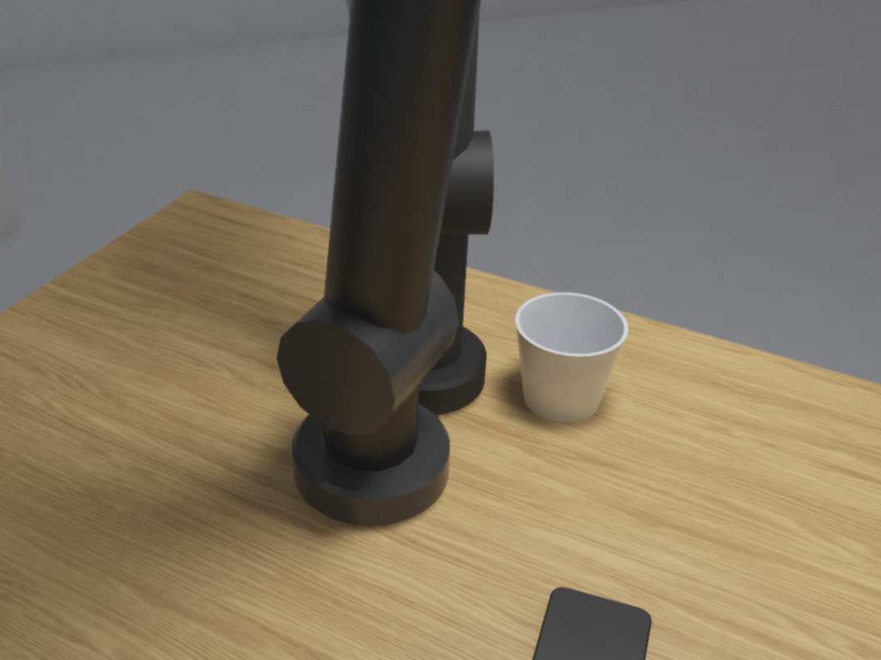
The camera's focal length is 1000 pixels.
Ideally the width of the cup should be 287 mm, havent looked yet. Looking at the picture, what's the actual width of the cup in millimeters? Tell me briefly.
In reality, the cup is 78 mm wide.

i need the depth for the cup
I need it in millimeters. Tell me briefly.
The distance from the camera to the cup is 804 mm.

